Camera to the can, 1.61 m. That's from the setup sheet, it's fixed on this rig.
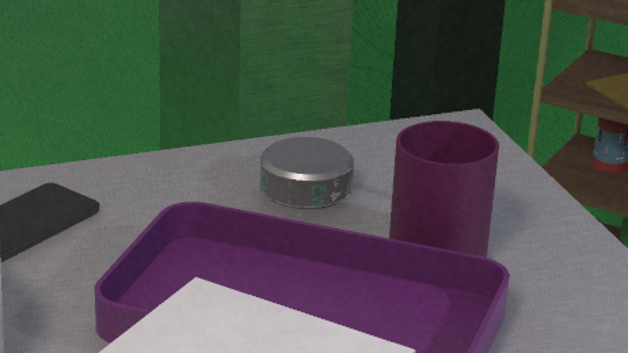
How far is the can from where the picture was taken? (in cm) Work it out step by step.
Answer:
Depth = 161.0 cm (your figure)
Answer: 161.0 cm
